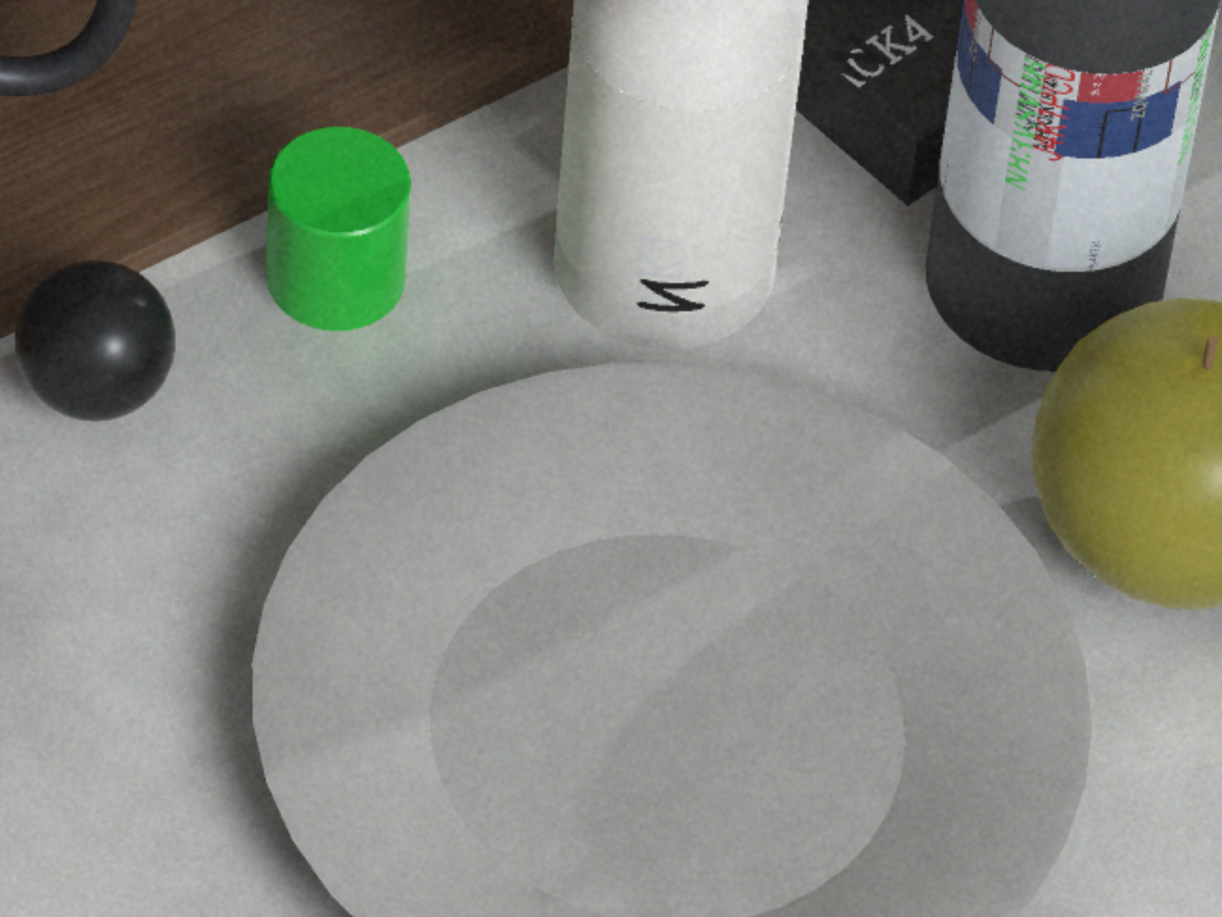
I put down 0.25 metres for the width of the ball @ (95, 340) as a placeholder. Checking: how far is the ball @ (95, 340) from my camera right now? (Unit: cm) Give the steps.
Actual span ≈ 3.9 cm
Opposite edges: (16, 340), (174, 340)
Span in pixels = 174 - 16 = 158 px
Focal length ≈ 6900 px
Depth = focal length * actual span / span in pixels = 6900 * 3.9 / 158 = 170.3 cm
